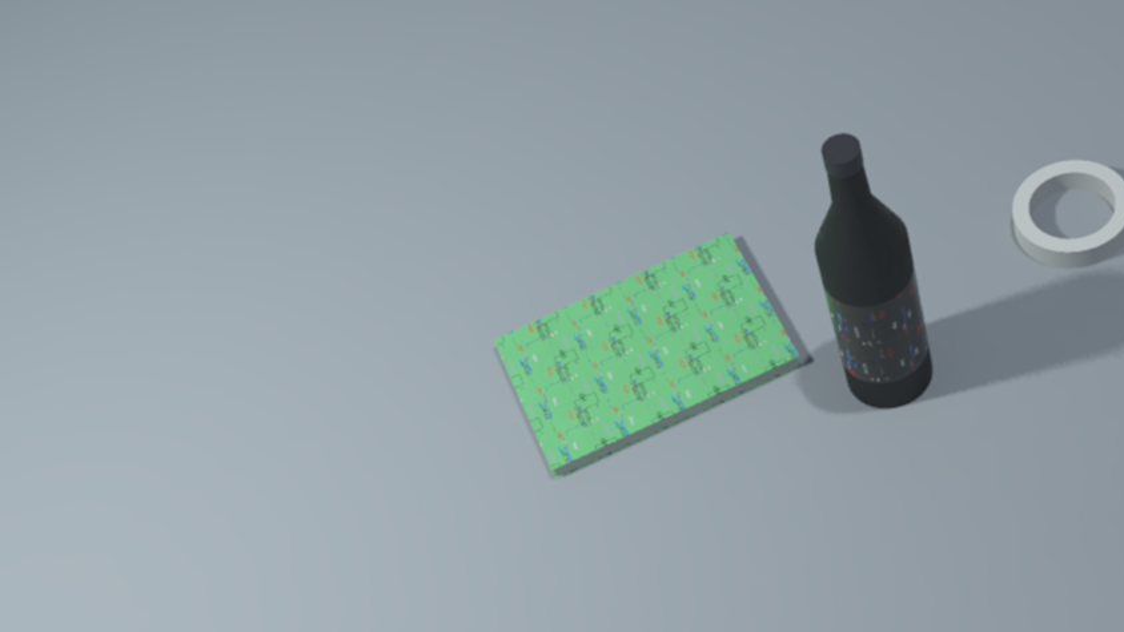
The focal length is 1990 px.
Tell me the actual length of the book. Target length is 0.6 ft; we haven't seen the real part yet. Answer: close to 0.8 ft
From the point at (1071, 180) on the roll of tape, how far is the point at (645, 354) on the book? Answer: I get 1.4 ft.
